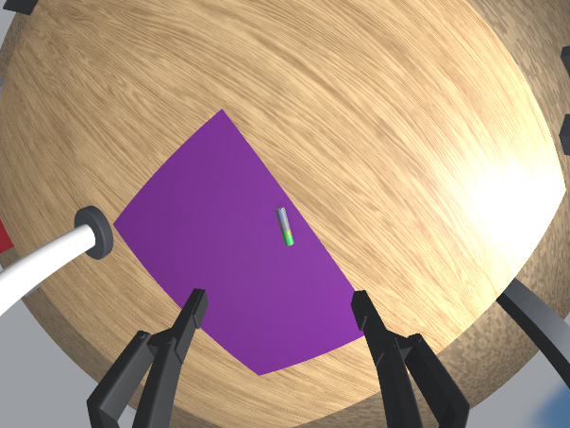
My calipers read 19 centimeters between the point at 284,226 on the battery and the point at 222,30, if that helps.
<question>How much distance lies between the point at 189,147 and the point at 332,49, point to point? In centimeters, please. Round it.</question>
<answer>Roughly 15 centimeters.</answer>
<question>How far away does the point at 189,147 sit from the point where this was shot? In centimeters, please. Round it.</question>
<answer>Roughly 19 centimeters.</answer>
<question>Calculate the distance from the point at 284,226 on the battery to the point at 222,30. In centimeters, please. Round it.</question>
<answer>19 centimeters.</answer>
